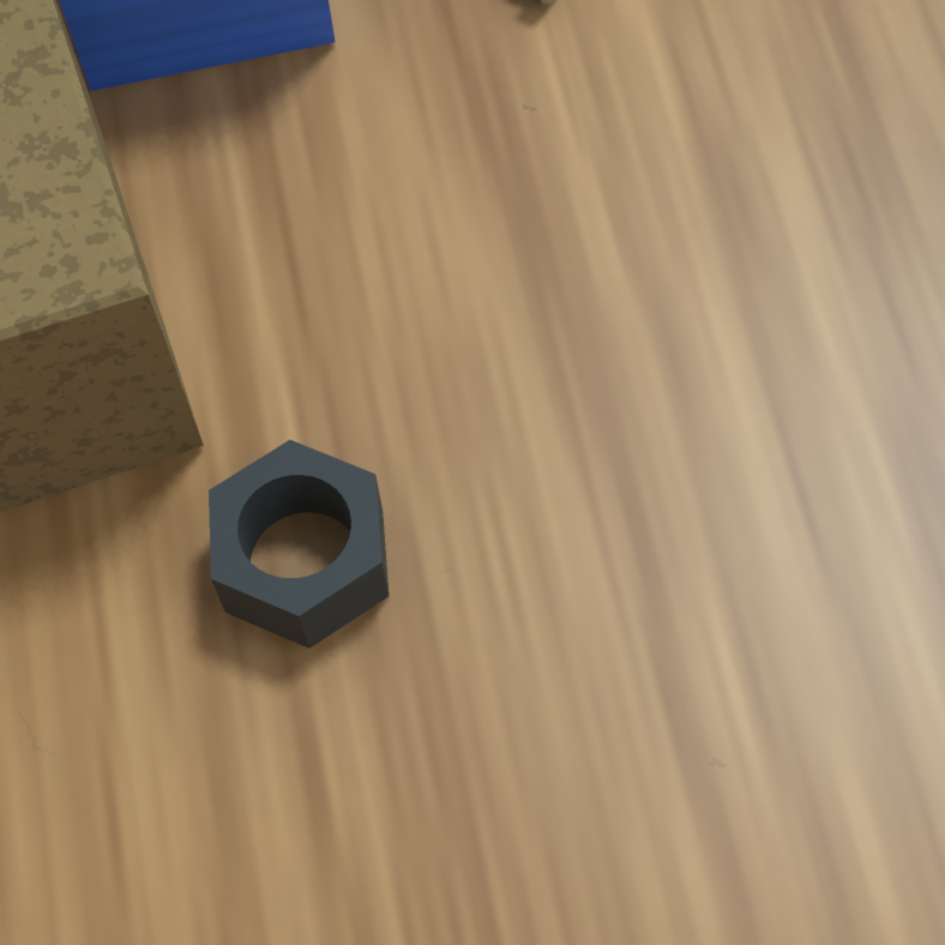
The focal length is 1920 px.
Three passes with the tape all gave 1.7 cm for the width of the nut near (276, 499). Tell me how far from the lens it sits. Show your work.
Physical size = 1.7 cm (your figure)
Edge pixels: (210, 551), (384, 538)
Size in pixels = √((384 − 210)² + (551 − 538)²) = 174 px
Depth = focal length × physical size / size in pixels = 1920 × 1.7 / 174 = 18.8 cm
